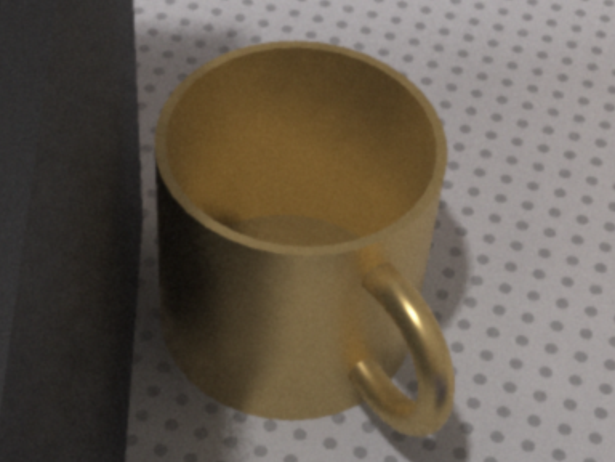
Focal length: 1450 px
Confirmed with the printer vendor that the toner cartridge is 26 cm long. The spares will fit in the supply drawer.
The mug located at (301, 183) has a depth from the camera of 48 cm.
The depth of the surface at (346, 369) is 43 cm.
